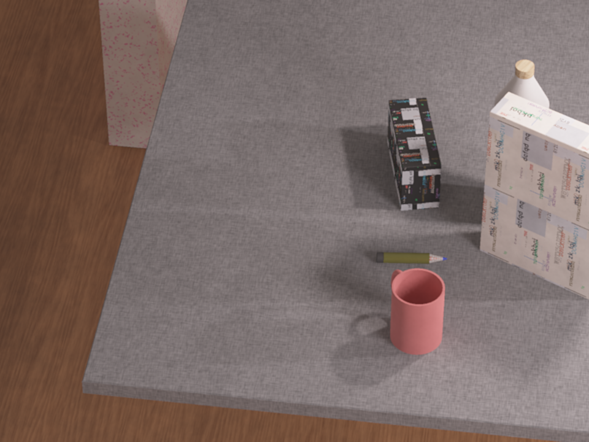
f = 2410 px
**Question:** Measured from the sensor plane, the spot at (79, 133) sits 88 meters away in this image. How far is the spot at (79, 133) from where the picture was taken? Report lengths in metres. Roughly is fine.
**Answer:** About 5.3 meters, going by the photo. Is 88 meters a typo?

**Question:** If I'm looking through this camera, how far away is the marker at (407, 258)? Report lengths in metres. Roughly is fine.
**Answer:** 3.9 meters

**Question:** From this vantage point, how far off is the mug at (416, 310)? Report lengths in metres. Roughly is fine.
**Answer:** 3.7 meters

